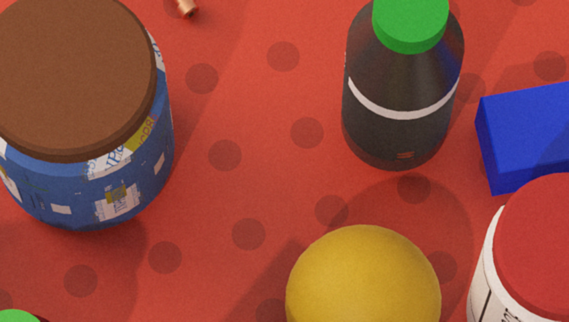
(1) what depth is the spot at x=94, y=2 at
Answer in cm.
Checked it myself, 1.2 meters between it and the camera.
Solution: 120 centimeters
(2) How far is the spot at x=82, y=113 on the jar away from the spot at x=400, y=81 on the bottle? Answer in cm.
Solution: 17.5 centimeters
